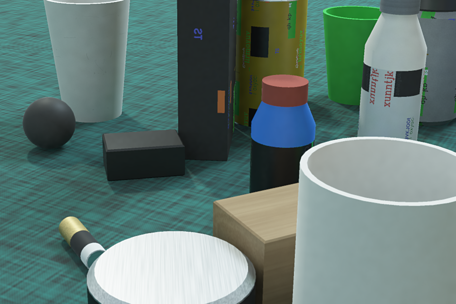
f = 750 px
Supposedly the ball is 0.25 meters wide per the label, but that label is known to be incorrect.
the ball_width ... 0.042 meters
